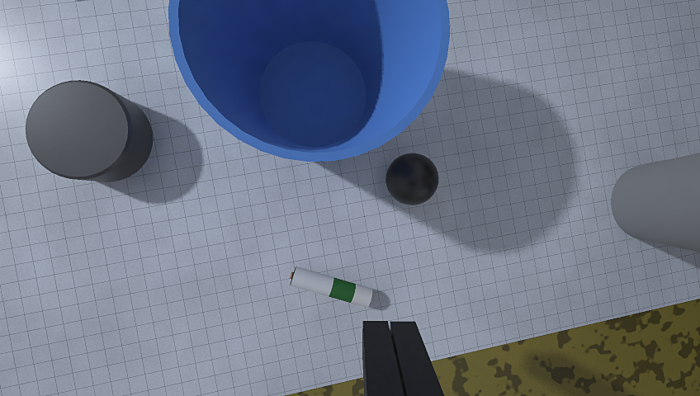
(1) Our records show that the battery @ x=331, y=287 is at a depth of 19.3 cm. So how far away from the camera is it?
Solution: 19.3 cm
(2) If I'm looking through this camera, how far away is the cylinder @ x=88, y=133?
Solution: 16.8 cm
